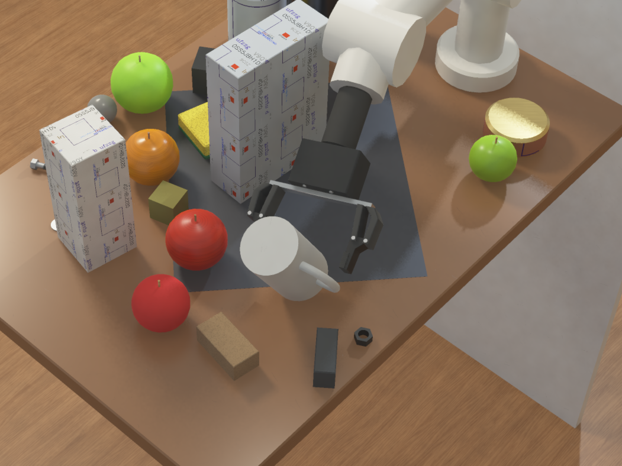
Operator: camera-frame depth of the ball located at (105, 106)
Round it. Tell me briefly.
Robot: The depth is 1.8 m.
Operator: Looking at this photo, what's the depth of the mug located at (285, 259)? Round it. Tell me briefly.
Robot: The depth is 1.5 m.
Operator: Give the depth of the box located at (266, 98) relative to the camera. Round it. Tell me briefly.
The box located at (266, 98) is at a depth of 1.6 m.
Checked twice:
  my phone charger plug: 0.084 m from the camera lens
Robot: The depth is 1.6 m.
